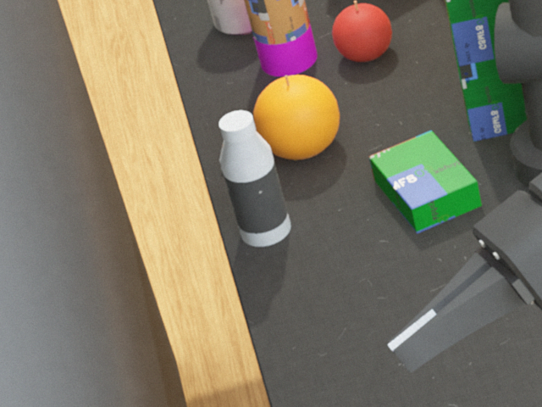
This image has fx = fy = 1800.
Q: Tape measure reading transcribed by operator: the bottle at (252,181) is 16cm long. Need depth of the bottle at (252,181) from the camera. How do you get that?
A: Real span = 16.0 cm (as stated)
Endpoints: (233, 111), (270, 244)
Apparent span = sqrt((270 - 233)^2 + (244 - 111)^2) = 138 px
Depth = focal length * real span / apparent span = 1800 * 16.0 / 138 = 208.7 cm
